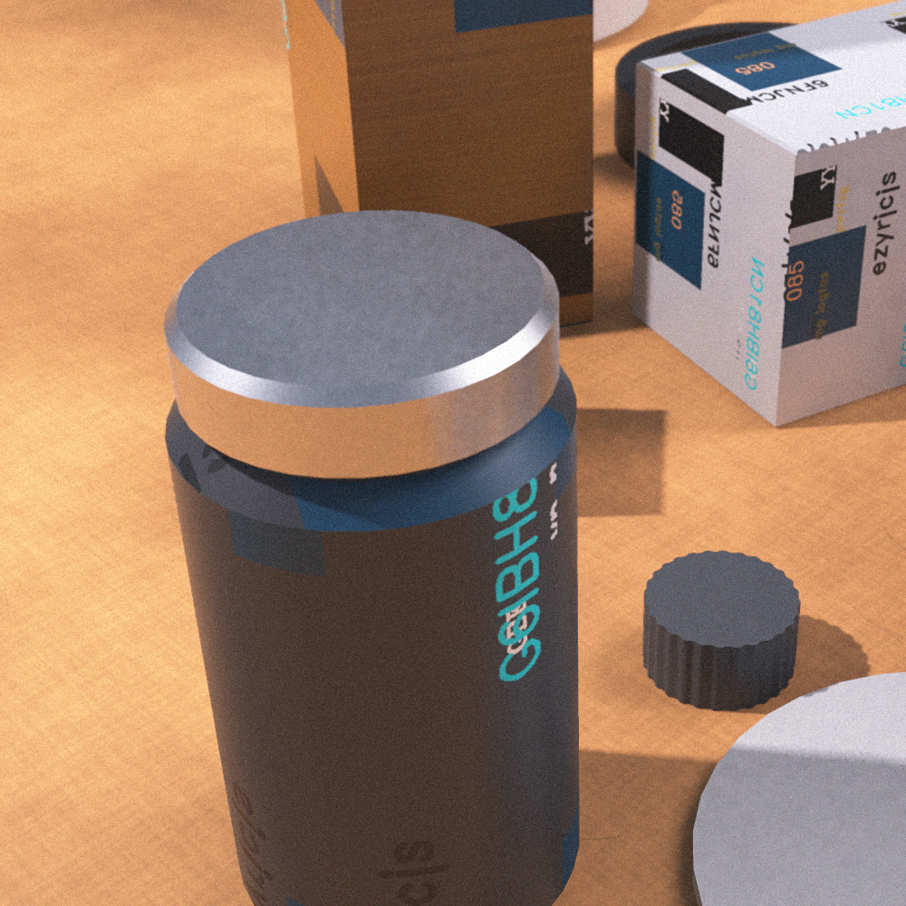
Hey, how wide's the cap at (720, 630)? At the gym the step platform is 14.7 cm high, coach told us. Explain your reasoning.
Distance from the camera ≈ 32.4 cm
Edge pixels: (643, 623), (796, 637)
Size in the image = √((796 − 643)² + (637 − 623)²) = 154 px
Focal length ≈ 1640 px
Real size = distance from the camera × size in the image ÷ focal length = 32.4 × 154 ÷ 1640 = 3.0 cm
